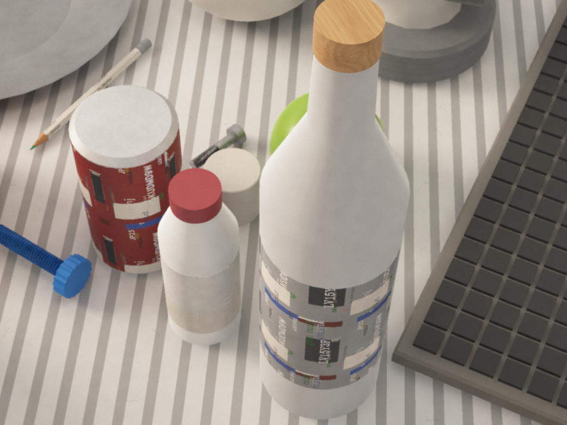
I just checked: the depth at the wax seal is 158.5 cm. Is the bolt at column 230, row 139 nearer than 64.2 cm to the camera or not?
No
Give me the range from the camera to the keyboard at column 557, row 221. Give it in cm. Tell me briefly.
75.5 cm or so.
